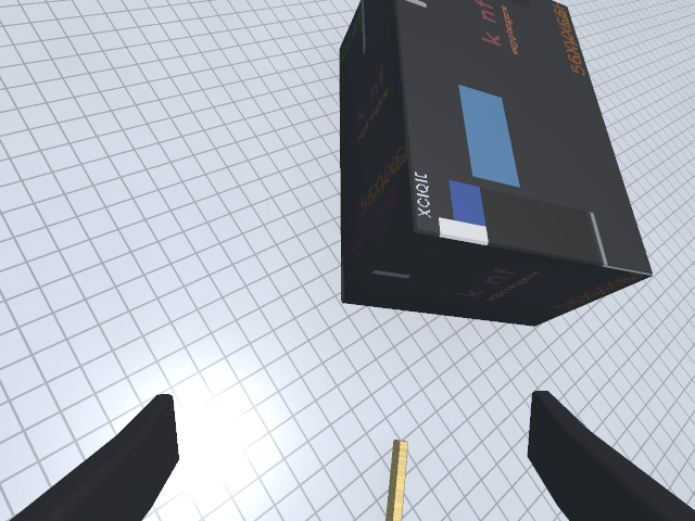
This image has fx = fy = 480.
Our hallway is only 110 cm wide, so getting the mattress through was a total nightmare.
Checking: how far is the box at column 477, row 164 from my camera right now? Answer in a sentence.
I'd estimate 16.4 cm.

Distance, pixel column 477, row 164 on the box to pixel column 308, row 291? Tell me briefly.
Looks like 8.1 cm.

